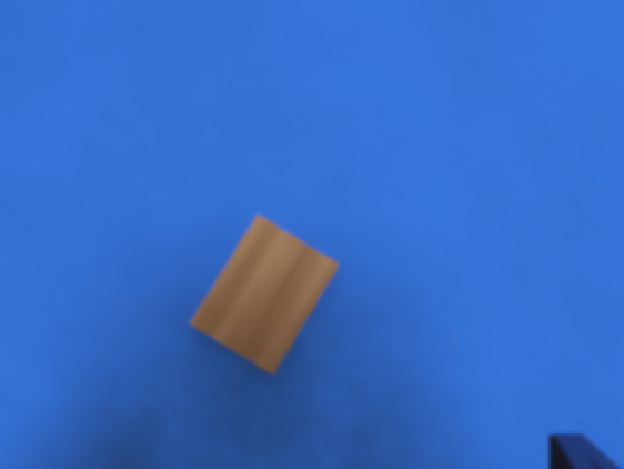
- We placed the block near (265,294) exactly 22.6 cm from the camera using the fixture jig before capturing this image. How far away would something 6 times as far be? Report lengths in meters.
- That would be 1.356 metres.
